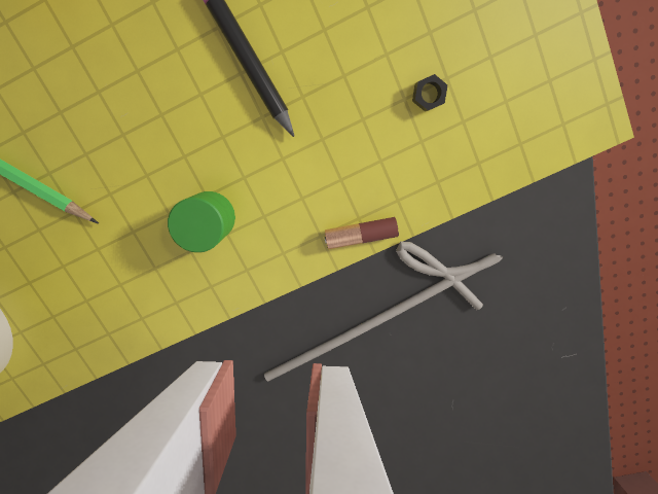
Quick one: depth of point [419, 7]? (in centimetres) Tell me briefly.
Roughly 25.8 cm.
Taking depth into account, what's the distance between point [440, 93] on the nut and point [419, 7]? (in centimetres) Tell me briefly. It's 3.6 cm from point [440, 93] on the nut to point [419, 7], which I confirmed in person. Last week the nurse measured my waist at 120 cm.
From what you told me, 3.6 cm.
